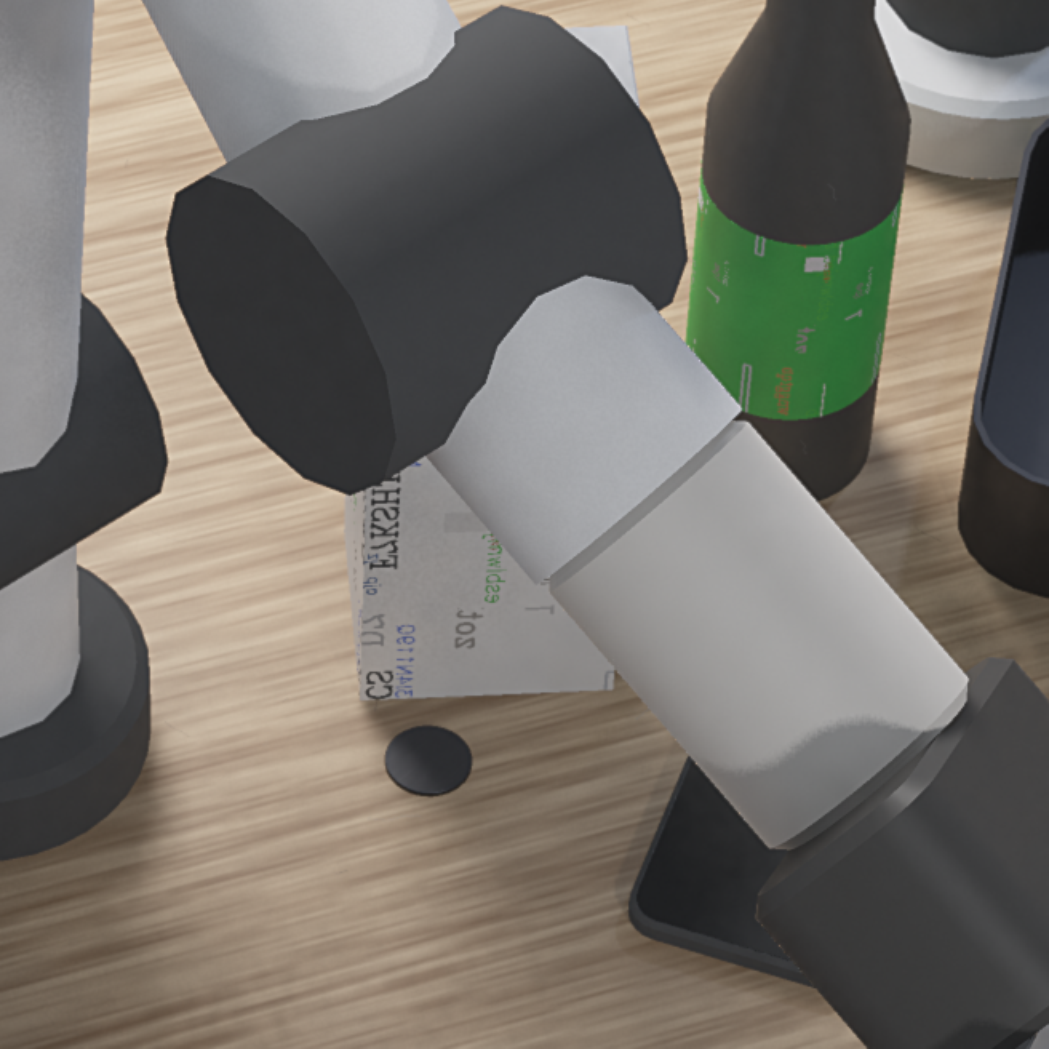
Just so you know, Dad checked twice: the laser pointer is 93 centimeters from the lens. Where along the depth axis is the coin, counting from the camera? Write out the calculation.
Actual span ≈ 2.5 cm
Edges: (386, 761), (470, 761)
Span in pixels = 470 - 386 = 84 px
Focal length ≈ 5510 px
Distance from the camera = focal length × actual span / span in pixels = 5510 × 2.5 / 84 = 164.0 cm
